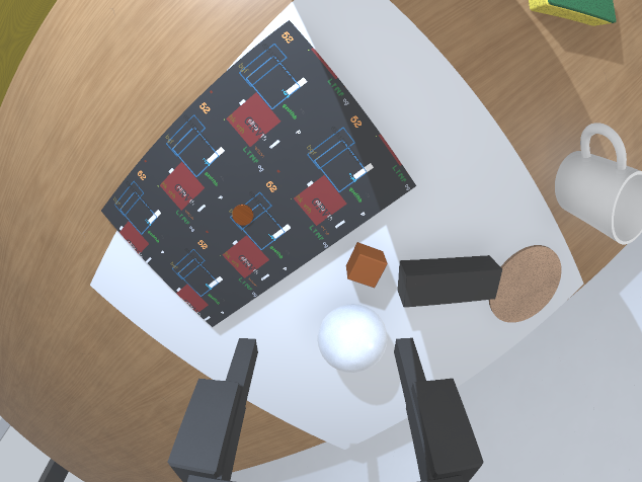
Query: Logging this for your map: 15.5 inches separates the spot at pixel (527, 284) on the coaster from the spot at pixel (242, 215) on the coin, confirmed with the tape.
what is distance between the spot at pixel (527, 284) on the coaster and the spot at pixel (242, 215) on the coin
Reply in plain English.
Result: The Euclidean distance from the spot at pixel (527, 284) on the coaster to the spot at pixel (242, 215) on the coin measures 15.5 inches.
